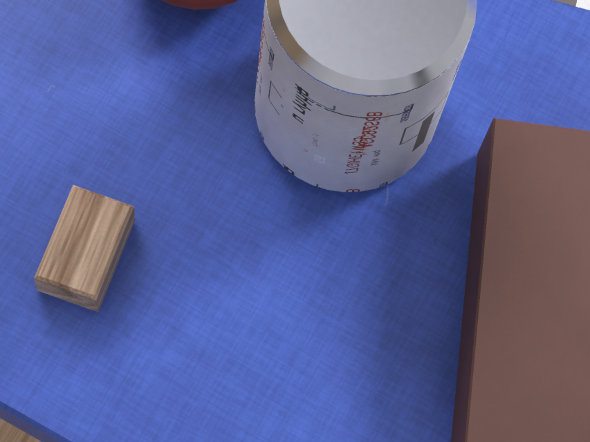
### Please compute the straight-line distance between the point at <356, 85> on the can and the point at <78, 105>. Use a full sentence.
Going straight from the point at <356, 85> on the can to the point at <78, 105> covers 15.2 cm.

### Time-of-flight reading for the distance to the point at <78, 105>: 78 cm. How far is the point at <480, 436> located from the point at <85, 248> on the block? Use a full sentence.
Between the point at <85, 248> on the block and the point at <480, 436>, the distance is 18.1 cm.

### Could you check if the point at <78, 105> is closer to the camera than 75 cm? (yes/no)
No

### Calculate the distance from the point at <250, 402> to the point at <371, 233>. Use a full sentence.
In the real scene, the point at <250, 402> and the point at <371, 233> are separated by 9.2 cm, point to point.

